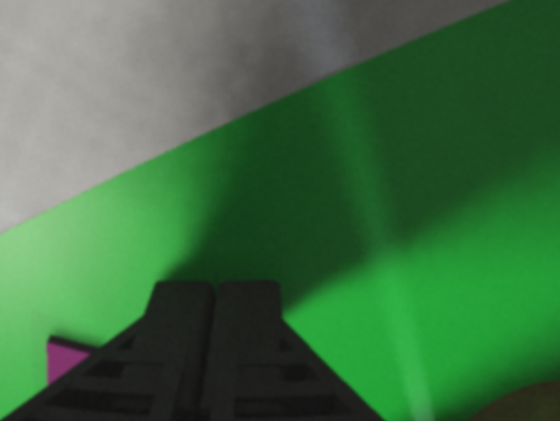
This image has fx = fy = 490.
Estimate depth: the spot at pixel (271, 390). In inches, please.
2.2 inches
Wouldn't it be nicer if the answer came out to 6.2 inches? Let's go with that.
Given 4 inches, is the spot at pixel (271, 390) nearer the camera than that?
yes
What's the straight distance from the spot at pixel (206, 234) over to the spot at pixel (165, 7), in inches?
1.4 inches
